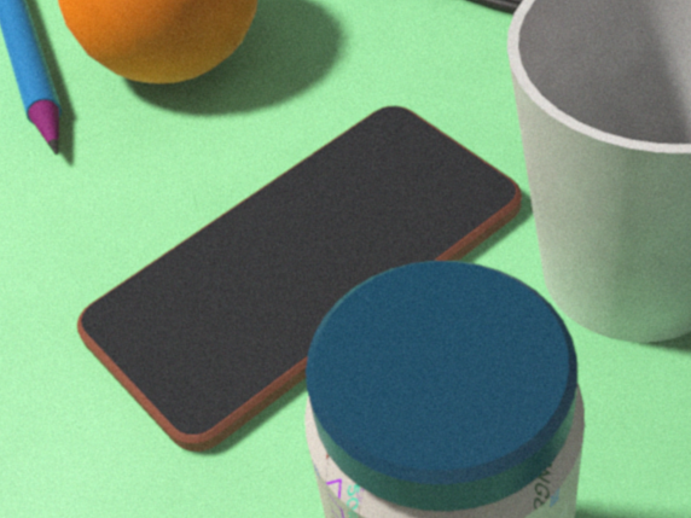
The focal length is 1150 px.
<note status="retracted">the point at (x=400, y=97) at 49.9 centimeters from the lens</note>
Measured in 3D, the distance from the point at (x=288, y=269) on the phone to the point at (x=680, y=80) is 14.1 centimeters.
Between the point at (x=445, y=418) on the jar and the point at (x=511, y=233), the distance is 18.2 centimeters.
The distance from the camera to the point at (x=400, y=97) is 45.1 centimeters.
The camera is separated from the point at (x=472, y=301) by 24.6 centimeters.
